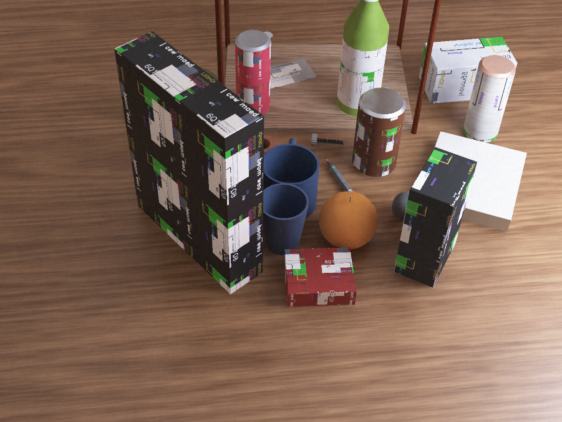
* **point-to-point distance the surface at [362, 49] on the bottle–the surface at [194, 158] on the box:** 383 millimetres.
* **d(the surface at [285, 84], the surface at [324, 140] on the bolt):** 151 millimetres.
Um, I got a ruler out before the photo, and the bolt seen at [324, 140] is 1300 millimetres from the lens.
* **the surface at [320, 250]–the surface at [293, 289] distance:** 78 millimetres.
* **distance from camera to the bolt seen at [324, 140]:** 1300 millimetres.
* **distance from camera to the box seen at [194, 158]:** 984 millimetres.
